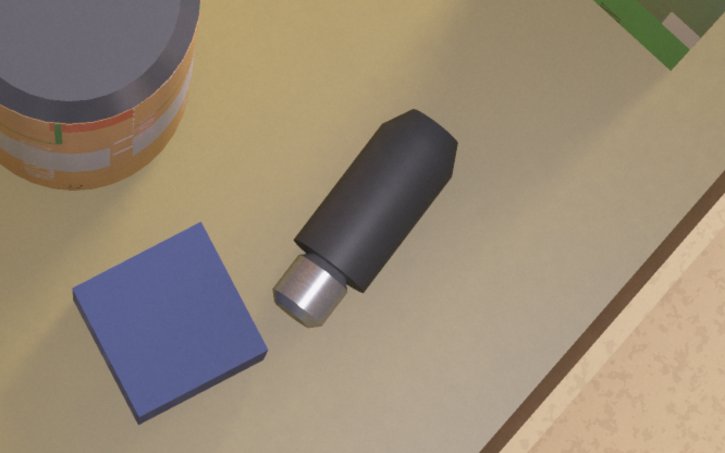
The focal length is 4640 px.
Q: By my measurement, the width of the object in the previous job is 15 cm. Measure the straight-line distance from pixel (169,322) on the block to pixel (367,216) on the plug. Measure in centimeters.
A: approximately 5.3 centimeters
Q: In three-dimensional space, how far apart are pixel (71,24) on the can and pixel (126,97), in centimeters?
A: approximately 1.8 centimeters
